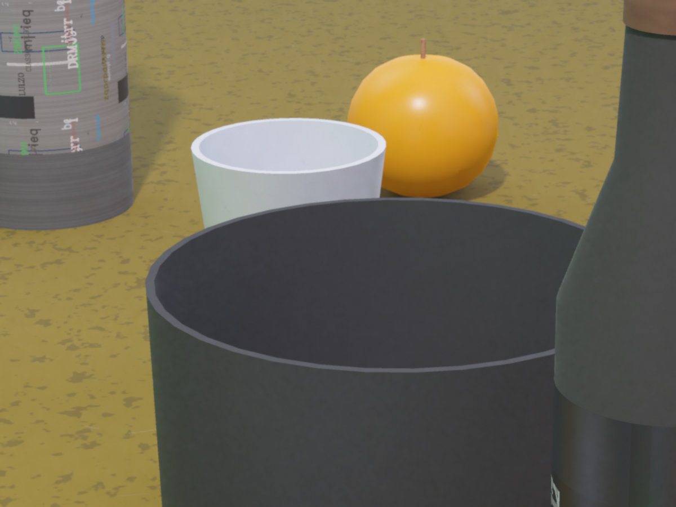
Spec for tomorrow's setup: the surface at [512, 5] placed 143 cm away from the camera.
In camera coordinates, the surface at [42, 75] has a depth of 101 cm.
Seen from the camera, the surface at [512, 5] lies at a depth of 151 cm.
